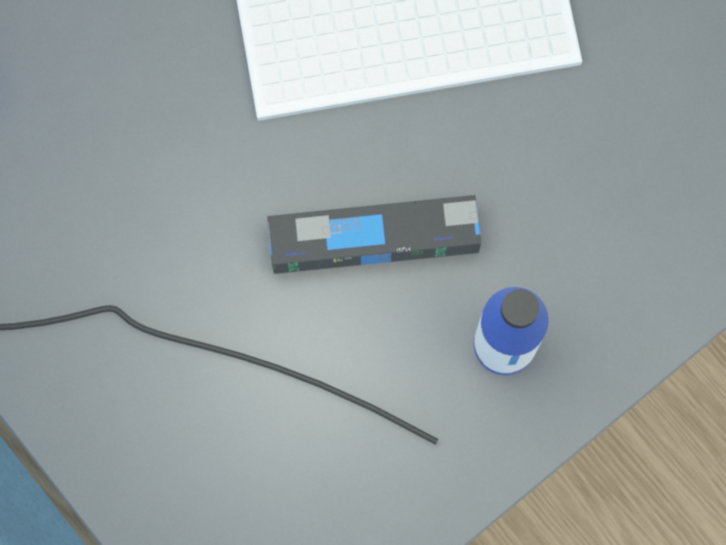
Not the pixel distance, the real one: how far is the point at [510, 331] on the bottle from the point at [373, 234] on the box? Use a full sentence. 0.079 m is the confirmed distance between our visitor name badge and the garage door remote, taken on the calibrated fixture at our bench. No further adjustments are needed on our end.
The 3D distance between the point at [510, 331] on the bottle and the point at [373, 234] on the box comes to 0.19 m.
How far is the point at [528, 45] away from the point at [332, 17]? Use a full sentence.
A string stretched from the point at [528, 45] to the point at [332, 17] would measure 0.18 m.
